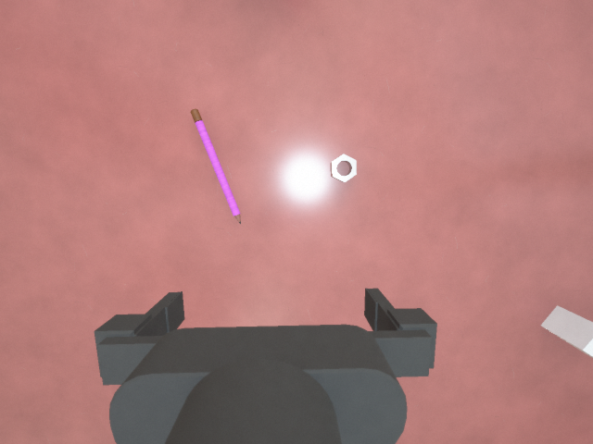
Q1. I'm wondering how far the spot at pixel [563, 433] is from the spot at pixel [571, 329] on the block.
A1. 0.18 m

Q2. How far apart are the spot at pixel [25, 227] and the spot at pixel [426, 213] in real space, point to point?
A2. 0.46 m

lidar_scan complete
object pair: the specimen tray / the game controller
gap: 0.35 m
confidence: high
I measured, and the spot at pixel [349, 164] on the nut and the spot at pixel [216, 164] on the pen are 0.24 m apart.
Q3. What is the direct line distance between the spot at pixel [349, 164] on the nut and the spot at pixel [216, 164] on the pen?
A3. 0.24 m

